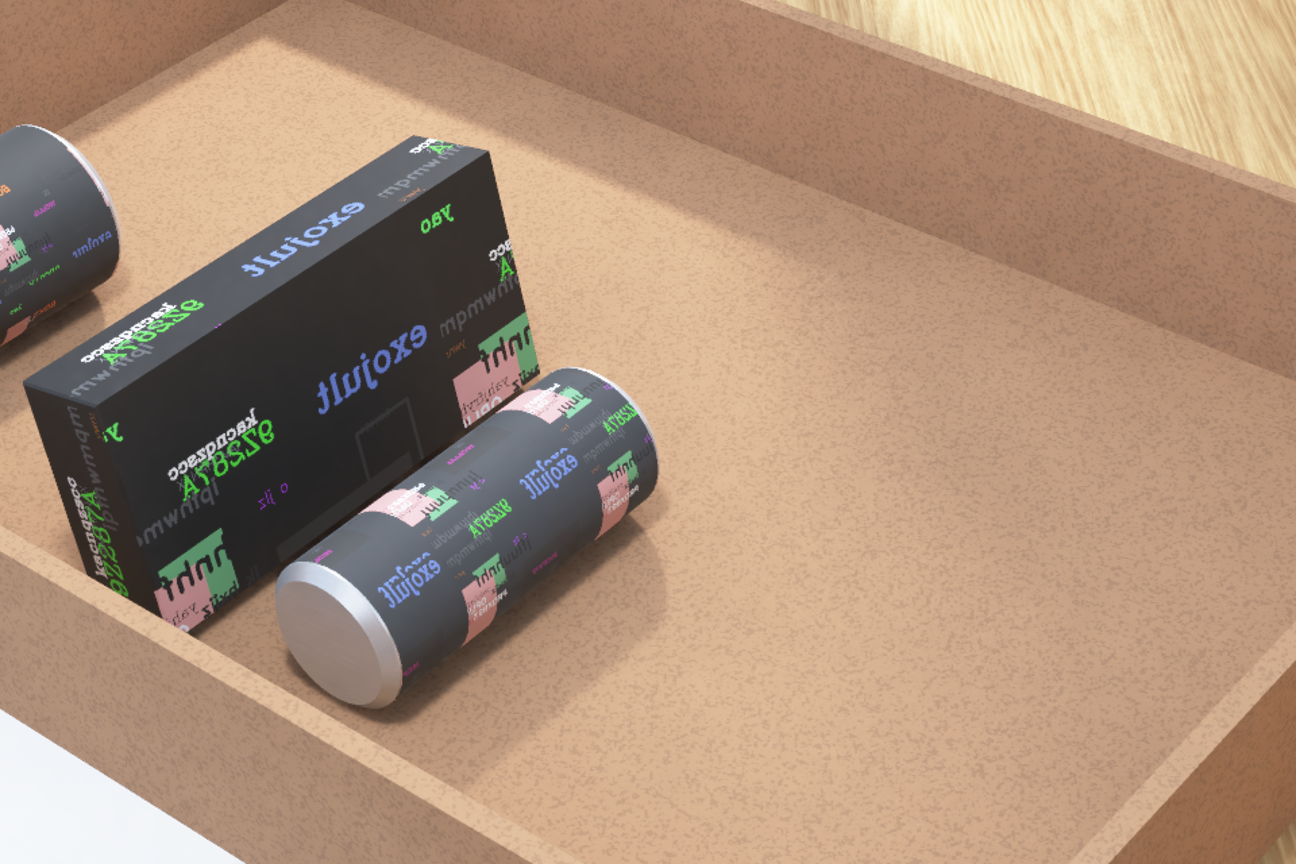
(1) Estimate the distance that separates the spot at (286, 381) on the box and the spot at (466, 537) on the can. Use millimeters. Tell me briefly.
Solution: About 87 millimetres apart.
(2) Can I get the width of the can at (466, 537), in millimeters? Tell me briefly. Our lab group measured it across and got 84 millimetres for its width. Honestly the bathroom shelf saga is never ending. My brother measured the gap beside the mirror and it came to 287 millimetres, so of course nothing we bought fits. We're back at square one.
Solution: 84 millimetres
